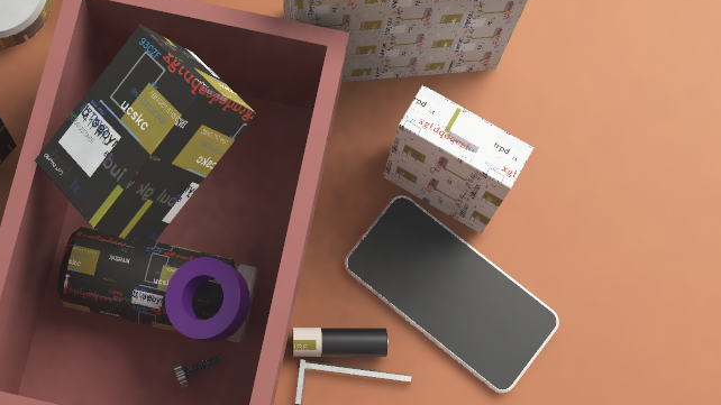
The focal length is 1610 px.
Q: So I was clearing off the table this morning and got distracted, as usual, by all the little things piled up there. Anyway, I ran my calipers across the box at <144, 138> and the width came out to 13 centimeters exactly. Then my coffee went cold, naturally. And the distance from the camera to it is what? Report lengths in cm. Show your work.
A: Real size = 13.0 cm (as stated)
Opposite edges: (82, 215), (202, 62)
Size in the image = sqrt((202 - 82)^2 + (215 - 62)^2) = 194 px
Distance = focal length * real size / size in the image = 1610 * 13.0 / 194 = 107.9 cm
